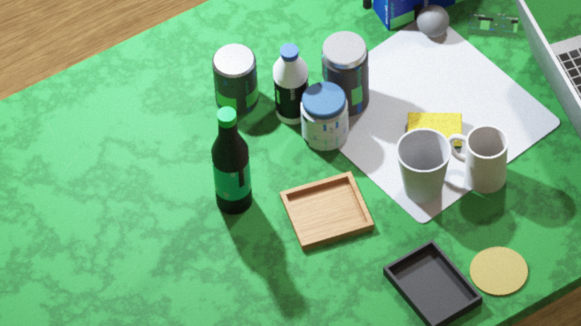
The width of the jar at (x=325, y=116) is 8 cm.
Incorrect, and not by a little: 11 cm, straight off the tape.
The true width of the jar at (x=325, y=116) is 11 cm.
